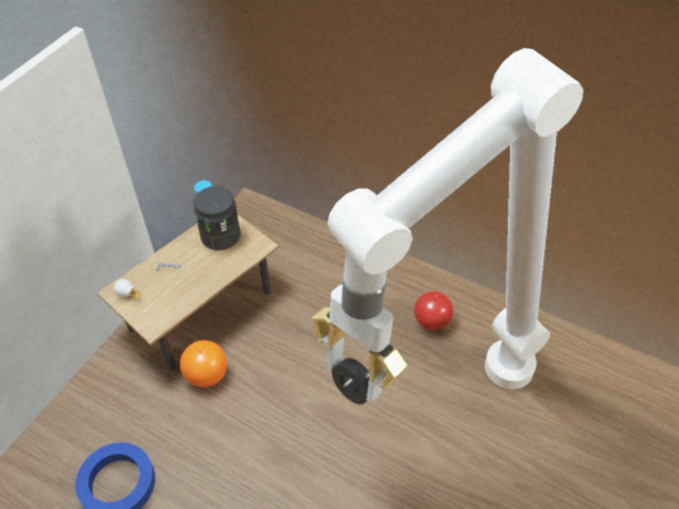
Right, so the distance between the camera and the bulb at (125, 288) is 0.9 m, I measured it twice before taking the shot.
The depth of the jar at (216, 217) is 0.91 m.
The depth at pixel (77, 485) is 0.84 m.
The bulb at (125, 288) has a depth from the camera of 0.9 m.
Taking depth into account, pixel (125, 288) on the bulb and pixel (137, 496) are 0.24 m apart.
